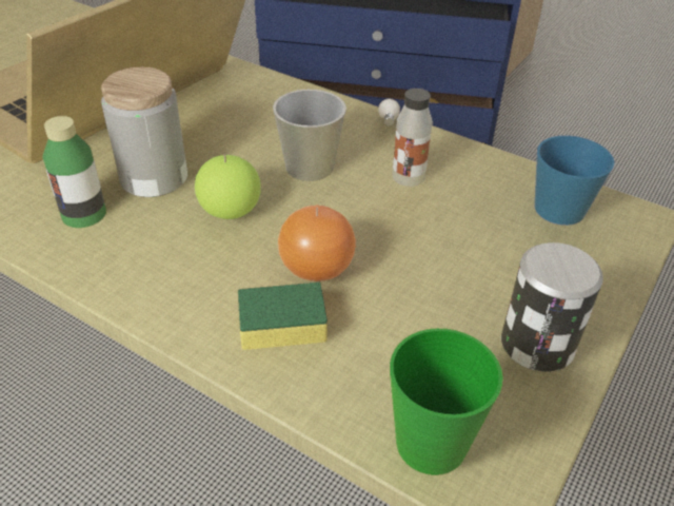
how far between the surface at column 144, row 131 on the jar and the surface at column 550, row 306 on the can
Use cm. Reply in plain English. In the real scene, the surface at column 144, row 131 on the jar and the surface at column 550, row 306 on the can are separated by 48.8 cm, point to point.
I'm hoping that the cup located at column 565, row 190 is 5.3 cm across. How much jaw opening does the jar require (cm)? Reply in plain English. The span of the jar from edge to edge is 8.2 cm.
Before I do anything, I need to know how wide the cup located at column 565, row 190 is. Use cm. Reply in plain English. For the cup located at column 565, row 190, the width is 7.9 cm.
